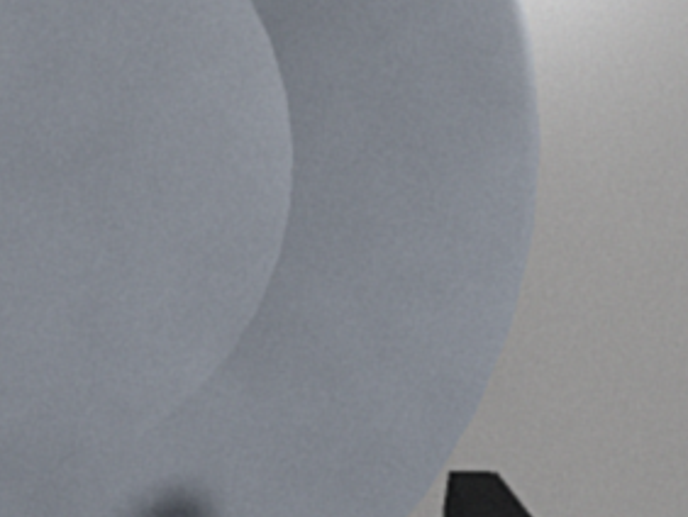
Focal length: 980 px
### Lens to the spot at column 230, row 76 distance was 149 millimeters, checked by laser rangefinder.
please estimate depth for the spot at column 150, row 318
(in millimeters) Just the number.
148

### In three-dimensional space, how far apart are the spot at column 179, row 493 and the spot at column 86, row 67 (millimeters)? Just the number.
66

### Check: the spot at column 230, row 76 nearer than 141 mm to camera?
No

